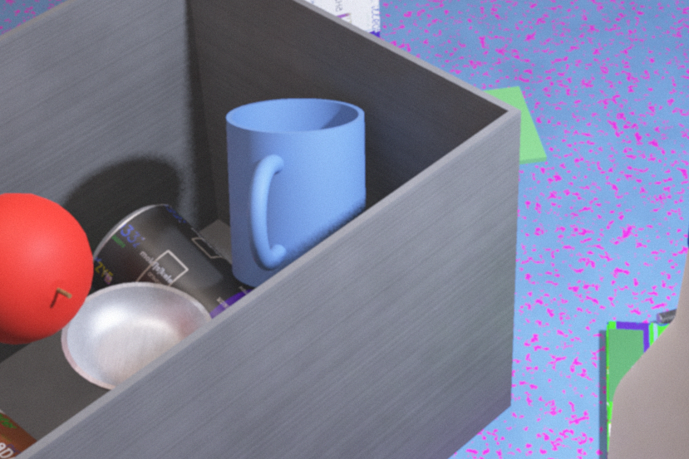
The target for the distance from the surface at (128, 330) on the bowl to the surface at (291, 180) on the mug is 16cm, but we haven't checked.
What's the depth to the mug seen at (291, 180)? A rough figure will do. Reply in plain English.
The distance from the camera to the mug seen at (291, 180) is 84cm.

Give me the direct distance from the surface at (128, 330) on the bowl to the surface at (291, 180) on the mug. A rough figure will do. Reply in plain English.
The vector from the surface at (128, 330) on the bowl to the surface at (291, 180) on the mug has a length of 12cm.

